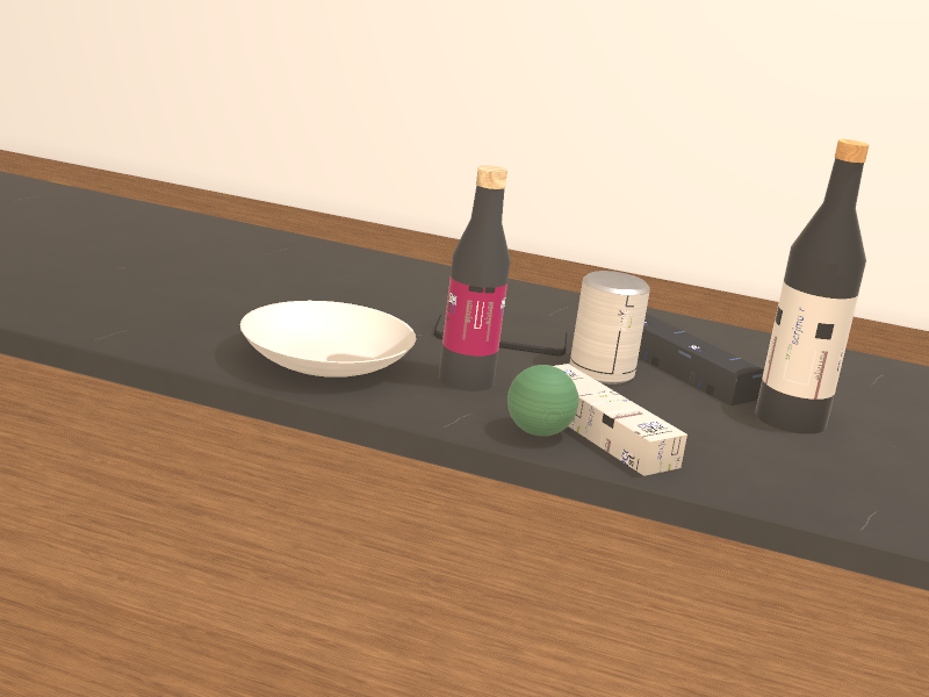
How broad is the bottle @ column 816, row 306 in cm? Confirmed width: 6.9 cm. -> 6.9 cm
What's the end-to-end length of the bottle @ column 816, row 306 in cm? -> 28.3 cm
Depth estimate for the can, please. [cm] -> 124.6 cm
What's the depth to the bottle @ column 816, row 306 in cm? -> 116.4 cm
